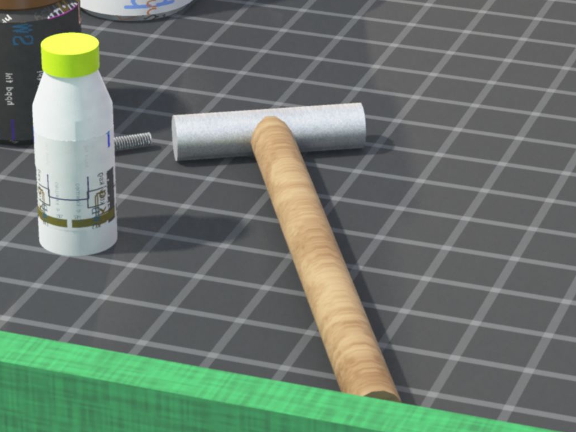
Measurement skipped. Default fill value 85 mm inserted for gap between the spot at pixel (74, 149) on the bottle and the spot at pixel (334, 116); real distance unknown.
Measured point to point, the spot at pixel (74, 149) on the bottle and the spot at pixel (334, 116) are 194 mm apart.
